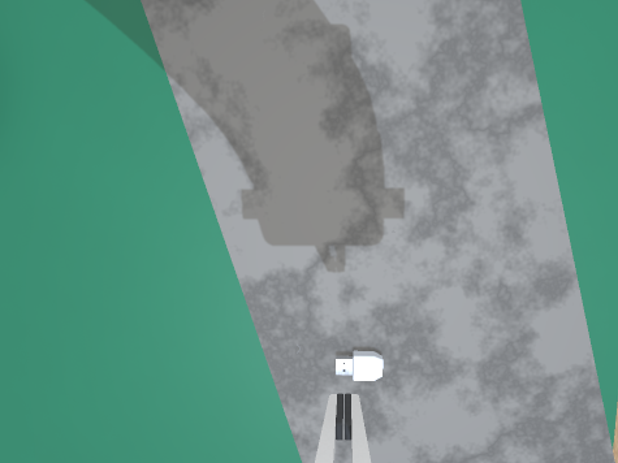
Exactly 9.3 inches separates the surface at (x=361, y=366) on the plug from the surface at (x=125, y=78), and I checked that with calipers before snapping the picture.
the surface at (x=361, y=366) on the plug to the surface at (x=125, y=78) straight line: 9.3 inches.
